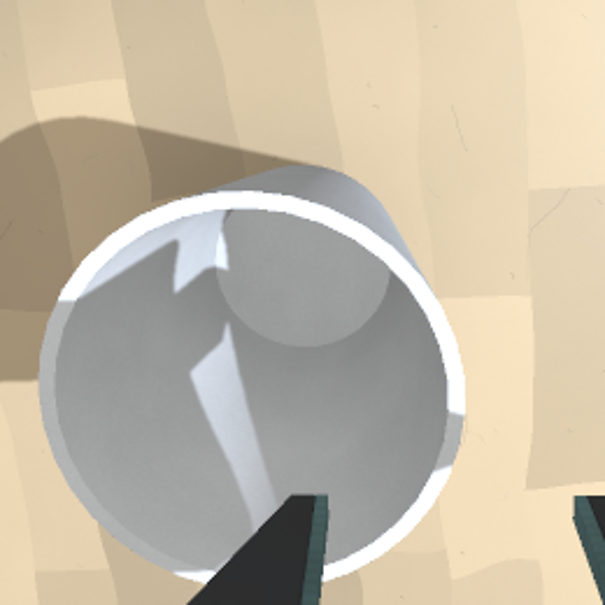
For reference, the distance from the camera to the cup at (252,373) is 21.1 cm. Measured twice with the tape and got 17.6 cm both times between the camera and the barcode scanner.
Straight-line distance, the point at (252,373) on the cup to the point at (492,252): 6.5 cm.
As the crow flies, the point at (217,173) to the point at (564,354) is 9.9 cm.
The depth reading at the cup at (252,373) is 21.1 cm.
